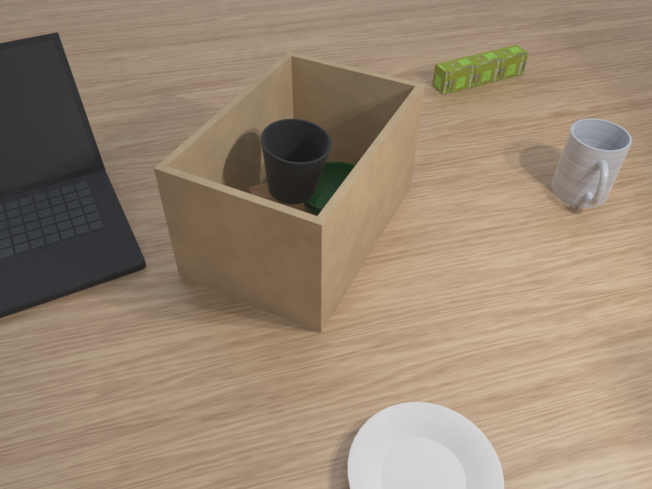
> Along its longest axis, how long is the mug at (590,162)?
Around 0.126 meters.
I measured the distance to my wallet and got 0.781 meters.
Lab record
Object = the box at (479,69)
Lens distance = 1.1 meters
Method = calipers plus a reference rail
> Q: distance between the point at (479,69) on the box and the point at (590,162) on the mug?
Around 0.354 meters.
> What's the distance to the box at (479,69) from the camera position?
1.1 meters.
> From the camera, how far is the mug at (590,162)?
Around 0.827 meters.
